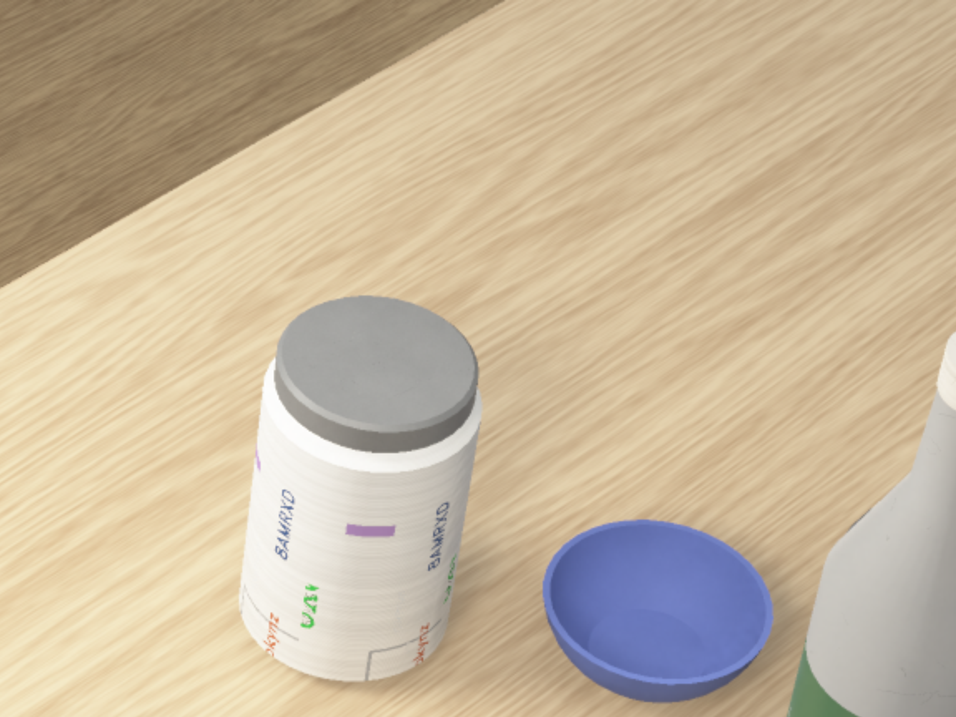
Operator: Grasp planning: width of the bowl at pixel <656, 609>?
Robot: Probably around 0.09 m.
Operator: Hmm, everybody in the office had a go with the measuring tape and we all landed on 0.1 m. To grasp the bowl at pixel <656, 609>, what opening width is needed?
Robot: Based on your figure, 0.1 m.
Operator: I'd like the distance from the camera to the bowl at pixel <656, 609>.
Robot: The camera is 1.97 m from the bowl at pixel <656, 609>.
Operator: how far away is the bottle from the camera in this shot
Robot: 1.7 m from the camera.
